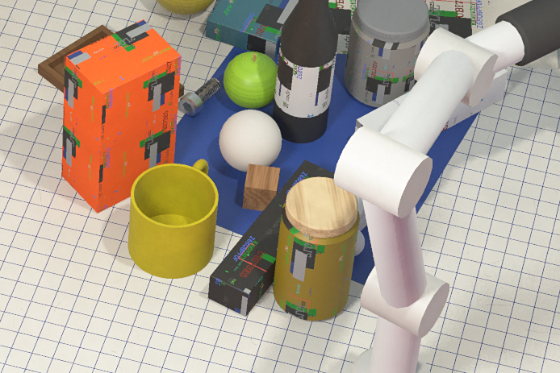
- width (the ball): 0.07 m
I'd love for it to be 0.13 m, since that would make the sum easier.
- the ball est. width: 0.07 m
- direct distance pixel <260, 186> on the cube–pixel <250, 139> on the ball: 0.05 m
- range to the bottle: 2.83 m
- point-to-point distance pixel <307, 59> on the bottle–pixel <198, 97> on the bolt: 0.15 m
